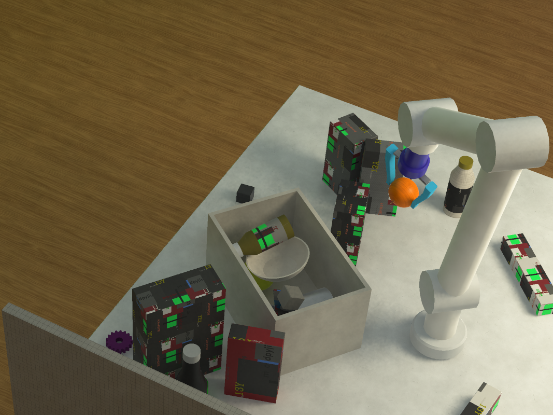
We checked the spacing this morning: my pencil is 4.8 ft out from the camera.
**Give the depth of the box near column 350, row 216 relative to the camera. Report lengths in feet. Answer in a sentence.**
The box near column 350, row 216 sits about 8.1 ft away.

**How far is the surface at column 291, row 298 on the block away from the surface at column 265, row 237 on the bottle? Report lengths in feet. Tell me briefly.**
About 0.5 ft.

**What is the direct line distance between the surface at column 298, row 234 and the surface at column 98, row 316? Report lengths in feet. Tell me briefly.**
3.4 ft or so.

